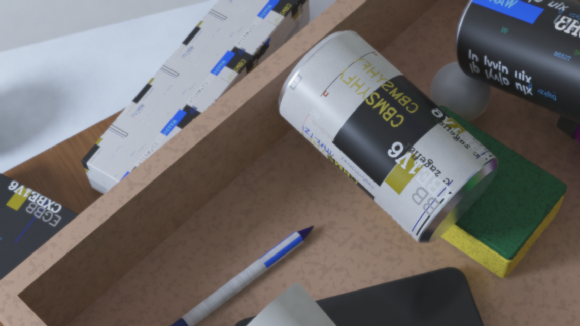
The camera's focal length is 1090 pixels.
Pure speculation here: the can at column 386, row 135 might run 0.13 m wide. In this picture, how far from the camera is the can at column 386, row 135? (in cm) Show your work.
True size ≈ 6.4 cm
Endpoints: (346, 175), (423, 92)
Size in pixels = √((423 − 346)² + (175 − 92)²) = 113 px
Distance from the camera = focal length × true size / size in pixels = 1090 × 6.4 / 113 = 61.7 cm
